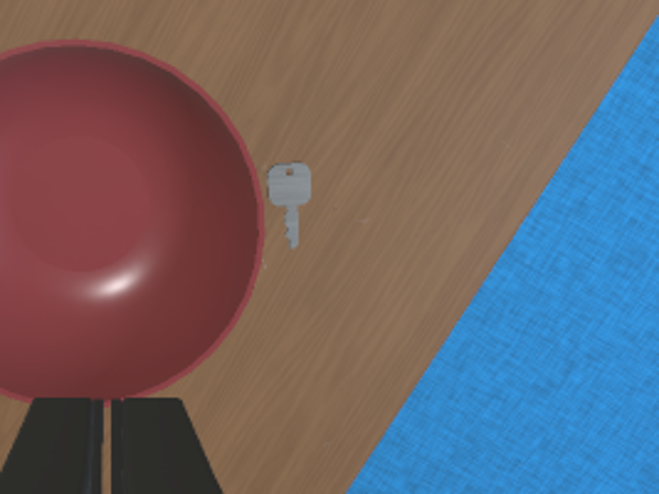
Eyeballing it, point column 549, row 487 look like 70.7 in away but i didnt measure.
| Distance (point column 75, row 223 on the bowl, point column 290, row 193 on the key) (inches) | 4.6 |
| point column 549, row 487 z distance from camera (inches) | 58 |
